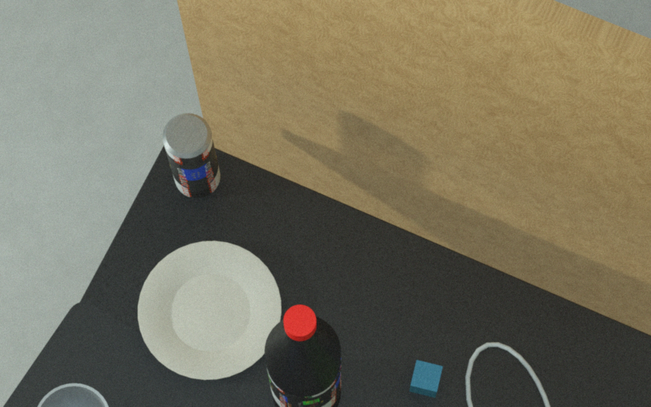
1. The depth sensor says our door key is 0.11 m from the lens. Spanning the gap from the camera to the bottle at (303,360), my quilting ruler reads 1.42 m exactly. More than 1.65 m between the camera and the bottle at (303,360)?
No.
